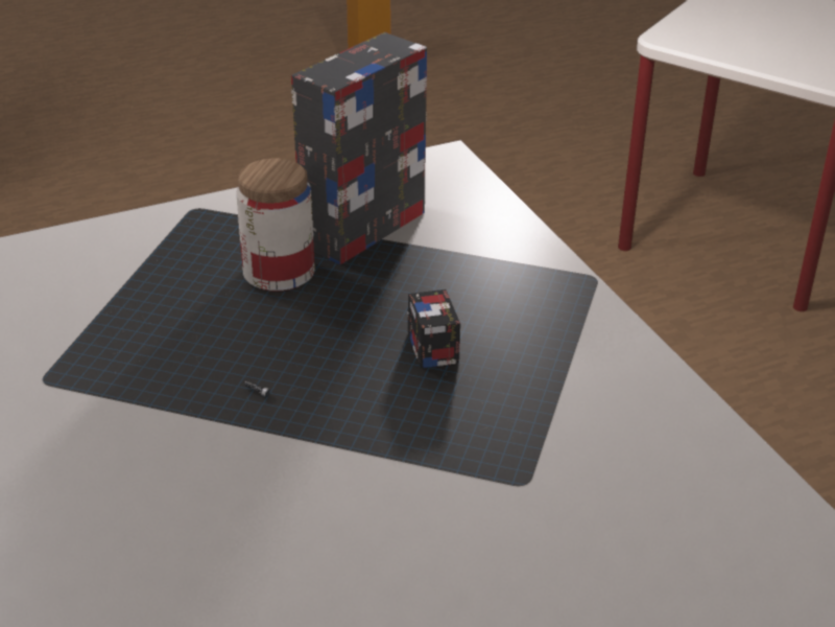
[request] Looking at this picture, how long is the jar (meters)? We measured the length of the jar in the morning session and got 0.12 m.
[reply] 0.12 m
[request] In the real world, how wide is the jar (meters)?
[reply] Roughly 0.06 m
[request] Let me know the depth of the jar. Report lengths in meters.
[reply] Roughly 1.11 m
